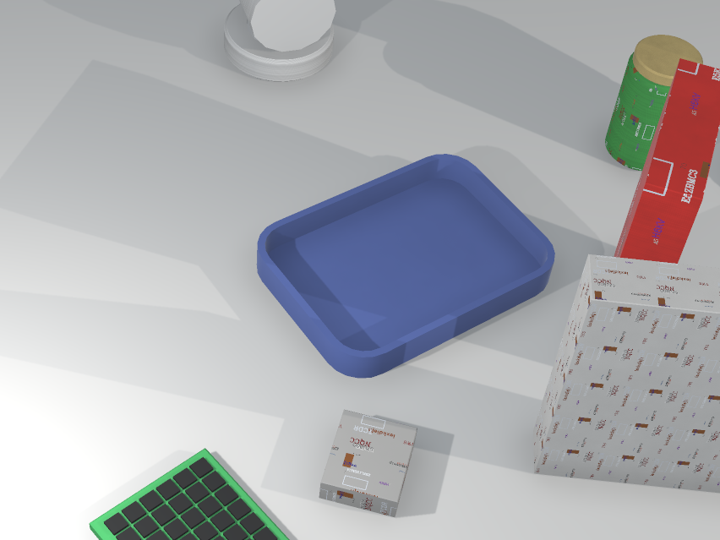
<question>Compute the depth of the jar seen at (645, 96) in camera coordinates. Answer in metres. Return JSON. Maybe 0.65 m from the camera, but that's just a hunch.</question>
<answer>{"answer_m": 1.48}</answer>
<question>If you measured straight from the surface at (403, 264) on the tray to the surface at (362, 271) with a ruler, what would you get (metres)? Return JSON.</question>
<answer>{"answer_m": 0.05}</answer>
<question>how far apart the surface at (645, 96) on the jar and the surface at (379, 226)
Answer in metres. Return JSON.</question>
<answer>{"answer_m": 0.34}</answer>
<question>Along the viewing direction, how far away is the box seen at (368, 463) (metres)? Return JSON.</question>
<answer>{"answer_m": 1.23}</answer>
